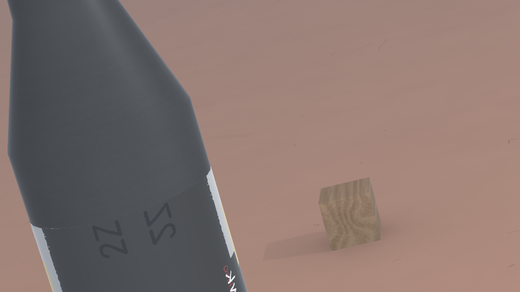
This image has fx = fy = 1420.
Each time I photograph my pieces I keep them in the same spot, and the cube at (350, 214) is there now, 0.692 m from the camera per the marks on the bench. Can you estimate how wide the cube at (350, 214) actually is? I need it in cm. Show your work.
Depth ≈ 69.2 cm (as stated)
Endpoints: (322, 220), (377, 207)
Size in the image = √((377 - 322)² + (220 - 207)²) = 57 px
Actual size = depth · size in the image / focal length = 69.2 · 57 / 1420 = 2.8 cm
